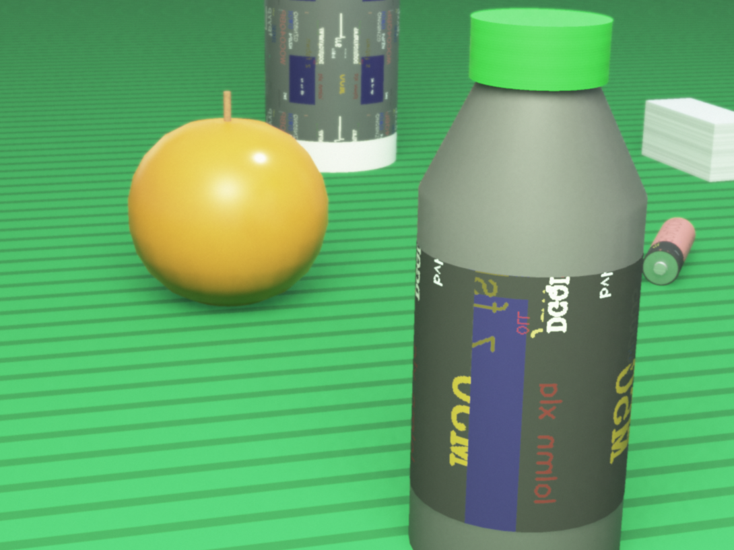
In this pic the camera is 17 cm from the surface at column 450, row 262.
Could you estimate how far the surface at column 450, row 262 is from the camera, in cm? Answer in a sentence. The z-distance from the camera to the surface at column 450, row 262 is 17 cm.
